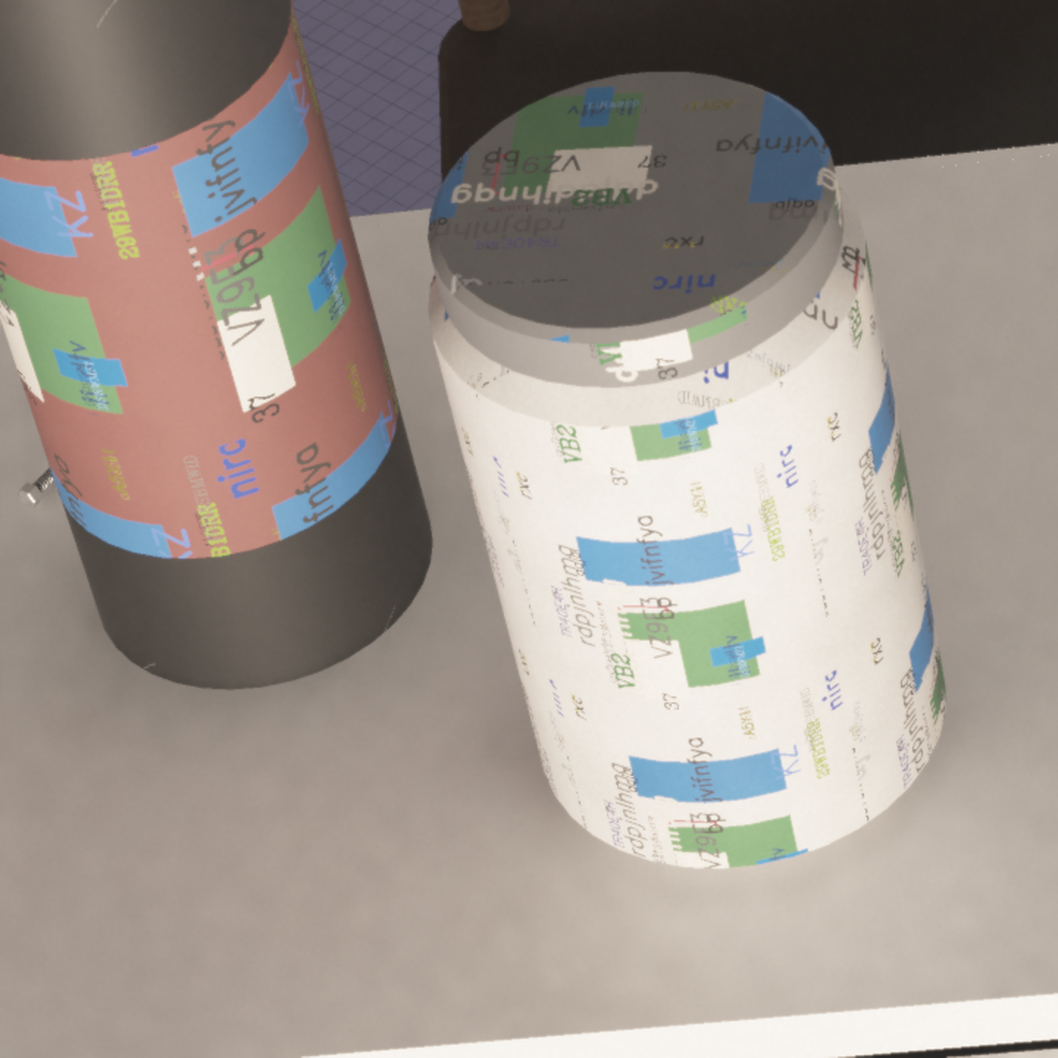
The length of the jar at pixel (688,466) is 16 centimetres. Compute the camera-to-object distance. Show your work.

Real size ≈ 16.0 cm (given)
Opposite edges: (596, 80), (791, 857)
Size in the image = sqrt((791 - 596)^2 + (857 - 80)^2) = 801 px
Focal length ≈ 5270 px
Distance from the camera = focal length * real size / size in the image = 5270 * 16.0 / 801 = 105.3 cm
